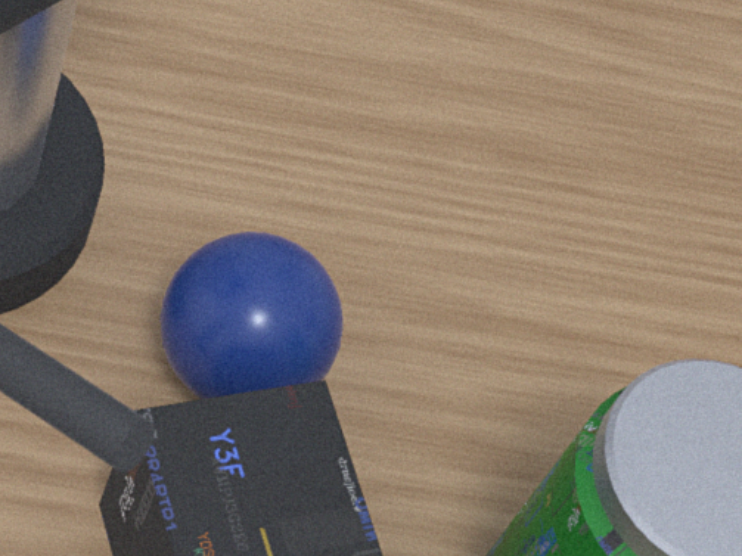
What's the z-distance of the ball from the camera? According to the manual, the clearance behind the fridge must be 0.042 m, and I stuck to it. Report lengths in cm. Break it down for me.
Actual size ≈ 6.5 cm
Edge pixels: (161, 325), (339, 297)
Size in the image = √((339 − 161)² + (325 − 297)²) = 180 px
Focal length ≈ 2180 px
Distance = focal length × actual size / size in the image = 2180 × 6.5 / 180 = 78.7 cm
